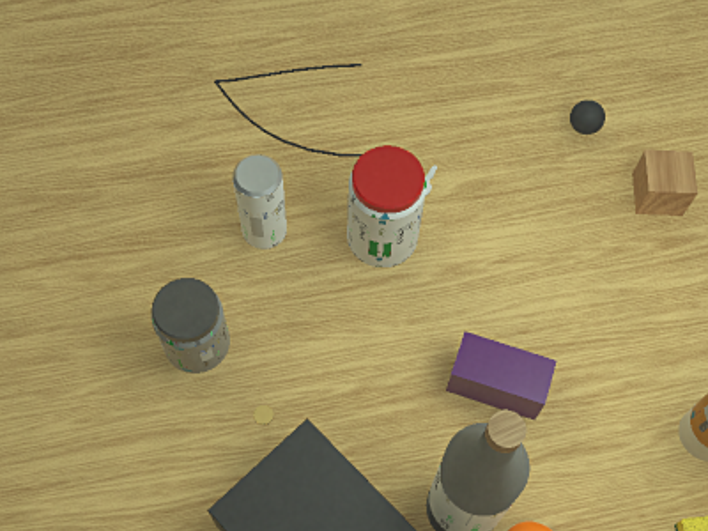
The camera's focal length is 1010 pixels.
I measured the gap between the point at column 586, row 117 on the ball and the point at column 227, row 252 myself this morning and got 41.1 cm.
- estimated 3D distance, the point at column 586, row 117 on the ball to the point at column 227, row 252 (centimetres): 41.1
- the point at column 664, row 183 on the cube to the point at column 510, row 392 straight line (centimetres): 28.4
